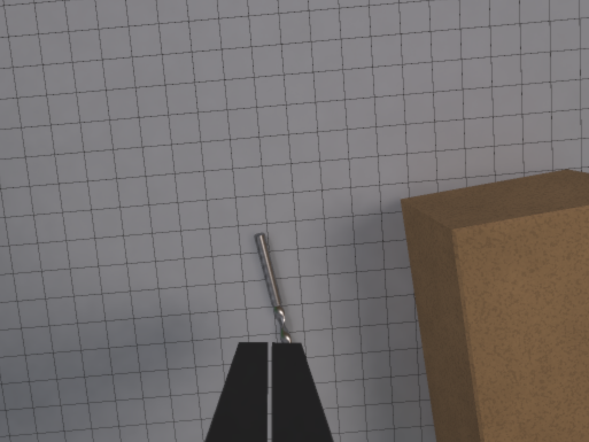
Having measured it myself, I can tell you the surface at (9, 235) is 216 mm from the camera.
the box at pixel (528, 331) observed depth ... 167 mm.
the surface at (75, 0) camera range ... 205 mm.
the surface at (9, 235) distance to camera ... 216 mm.
